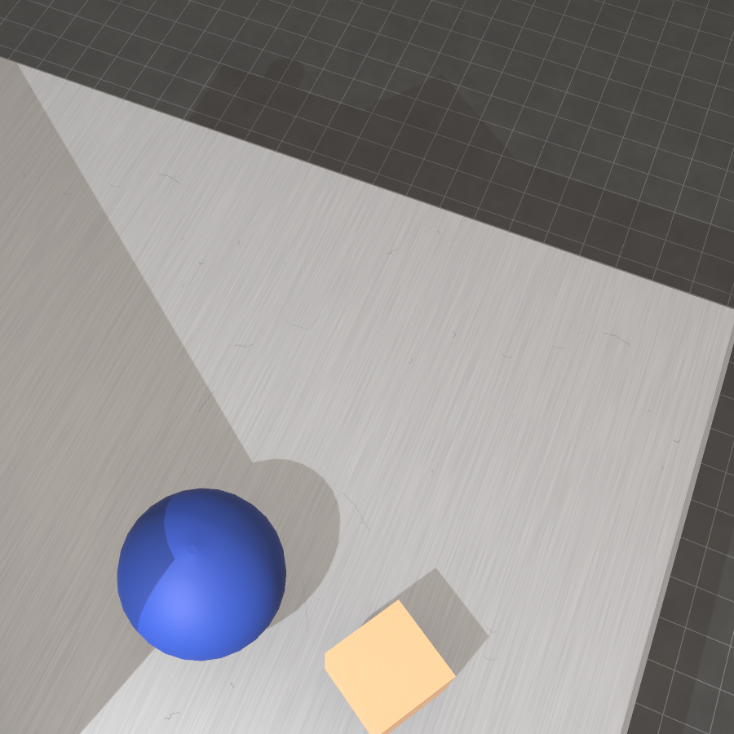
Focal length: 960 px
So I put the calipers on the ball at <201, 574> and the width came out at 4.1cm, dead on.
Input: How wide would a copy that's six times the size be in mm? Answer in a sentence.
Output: That would be 246 mm.
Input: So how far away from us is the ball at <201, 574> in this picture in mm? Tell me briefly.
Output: 223 mm from the camera.
